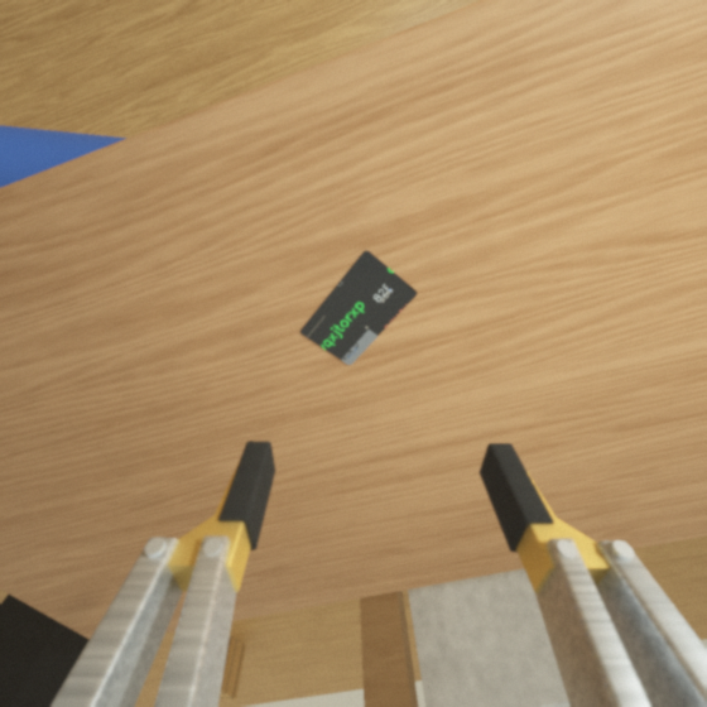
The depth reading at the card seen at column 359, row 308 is 26.1 cm.
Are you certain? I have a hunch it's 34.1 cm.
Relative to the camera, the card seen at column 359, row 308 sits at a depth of 26.1 cm.
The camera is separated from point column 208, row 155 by 20.6 cm.
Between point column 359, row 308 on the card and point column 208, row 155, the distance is 14.1 cm.
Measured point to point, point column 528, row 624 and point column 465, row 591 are 25.6 cm apart.
